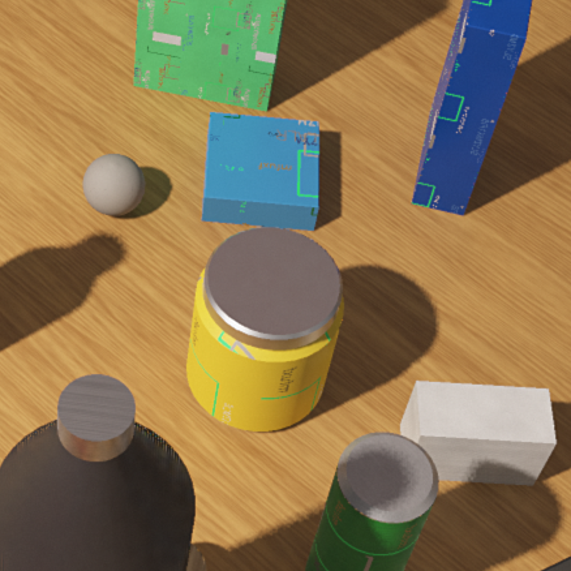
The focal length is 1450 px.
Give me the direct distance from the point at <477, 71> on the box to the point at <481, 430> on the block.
The distance is about 22.8 cm.

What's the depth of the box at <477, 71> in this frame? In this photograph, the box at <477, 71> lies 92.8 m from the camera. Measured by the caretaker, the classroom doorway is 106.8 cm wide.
About 92.8 cm, going by the photo. Is 92.8 m a typo?

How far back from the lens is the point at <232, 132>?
It's 102.3 cm away.

